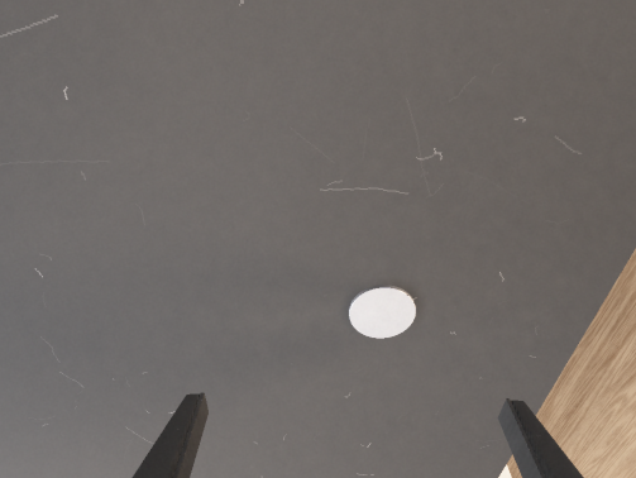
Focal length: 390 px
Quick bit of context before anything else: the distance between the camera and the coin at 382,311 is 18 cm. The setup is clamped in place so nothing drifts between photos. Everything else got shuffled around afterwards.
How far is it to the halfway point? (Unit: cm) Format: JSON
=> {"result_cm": 9}
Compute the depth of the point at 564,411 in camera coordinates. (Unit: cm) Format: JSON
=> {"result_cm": 80.2}
